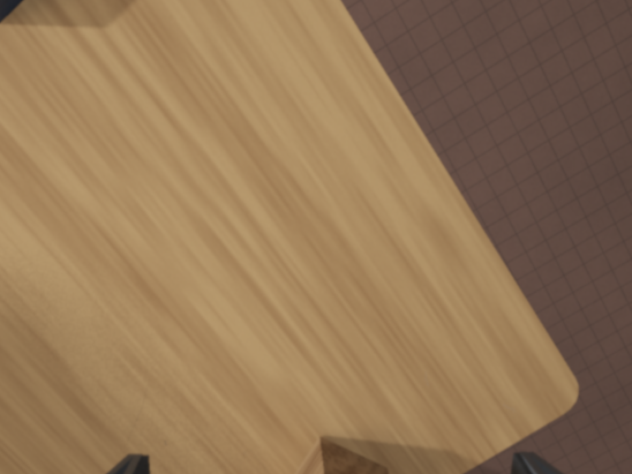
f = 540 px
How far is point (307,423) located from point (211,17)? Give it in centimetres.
Approximately 20.8 cm

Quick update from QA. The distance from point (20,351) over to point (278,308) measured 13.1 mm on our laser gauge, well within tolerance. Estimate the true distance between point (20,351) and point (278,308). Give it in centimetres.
It looks closer to 13.1 cm, so I'd double-check that 13.1 mm.

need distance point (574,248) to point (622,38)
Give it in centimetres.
Approximately 9.9 cm

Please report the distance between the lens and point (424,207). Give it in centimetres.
Approximately 25.9 cm

